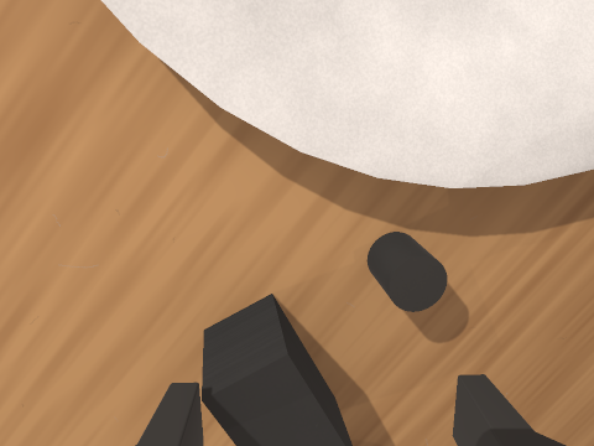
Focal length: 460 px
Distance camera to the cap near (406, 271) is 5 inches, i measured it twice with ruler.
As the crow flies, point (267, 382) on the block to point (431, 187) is 3 inches.
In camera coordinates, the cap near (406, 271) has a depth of 5 inches.
